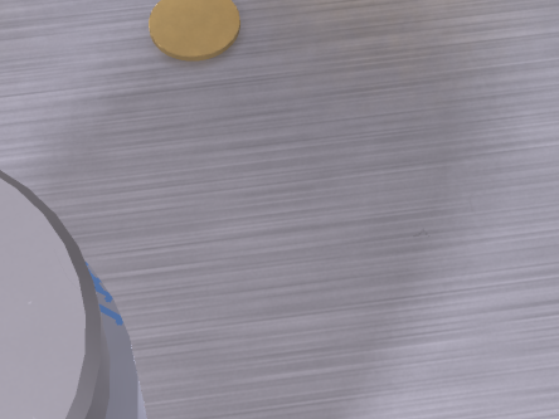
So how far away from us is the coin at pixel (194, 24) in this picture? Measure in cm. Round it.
45 centimetres

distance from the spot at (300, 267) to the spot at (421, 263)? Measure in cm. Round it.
3 centimetres

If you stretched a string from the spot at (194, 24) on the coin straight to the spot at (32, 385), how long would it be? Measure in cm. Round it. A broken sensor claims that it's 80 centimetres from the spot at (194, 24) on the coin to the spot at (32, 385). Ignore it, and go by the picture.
21 centimetres

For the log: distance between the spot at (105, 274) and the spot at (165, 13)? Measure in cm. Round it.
8 centimetres

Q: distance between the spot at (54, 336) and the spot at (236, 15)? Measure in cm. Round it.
20 centimetres

